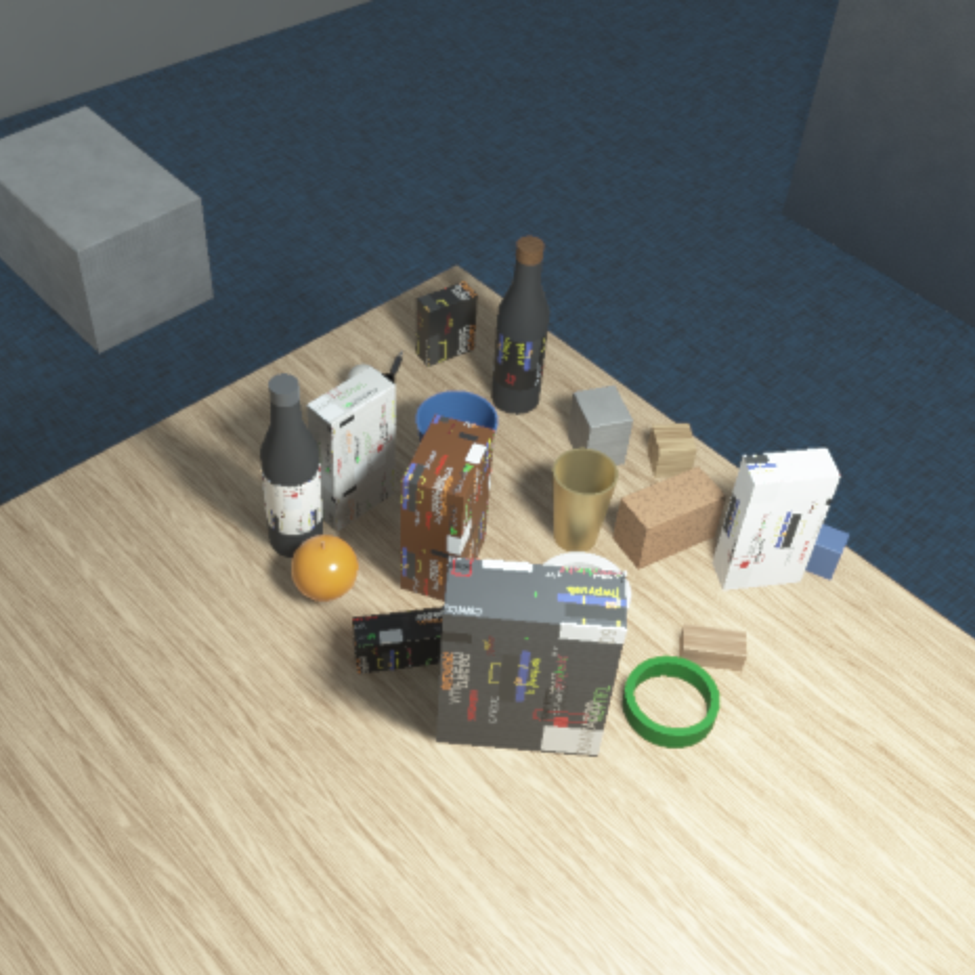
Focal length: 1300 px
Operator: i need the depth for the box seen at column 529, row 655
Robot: Around 114.9 cm.
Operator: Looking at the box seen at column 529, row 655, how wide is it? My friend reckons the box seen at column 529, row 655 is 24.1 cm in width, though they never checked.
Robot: Roughly 15.5 cm.
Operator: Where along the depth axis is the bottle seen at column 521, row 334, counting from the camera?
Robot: About 148.7 cm from the camera.
